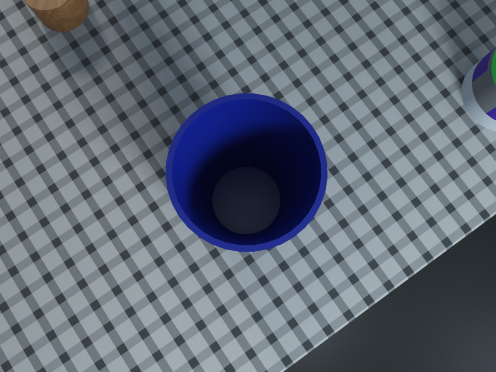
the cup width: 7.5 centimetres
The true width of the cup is 7.5 centimetres.
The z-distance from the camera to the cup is 30.5 centimetres.
